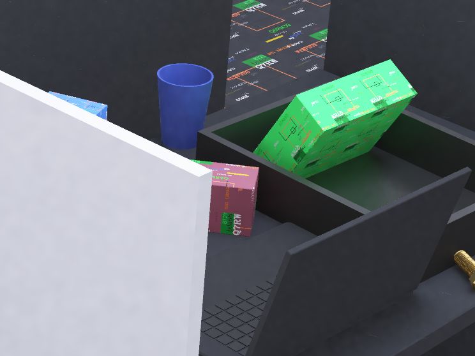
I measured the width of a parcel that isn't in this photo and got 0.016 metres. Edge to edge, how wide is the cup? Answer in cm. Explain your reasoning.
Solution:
Depth ≈ 261.9 cm
Edge pixels: (159, 106), (207, 106)
Size in pixels = 207 - 159 = 48 px
Focal length ≈ 1770 px
Actual size = depth × size in pixels / focal length = 261.9 × 48 / 1770 = 7.1 cm
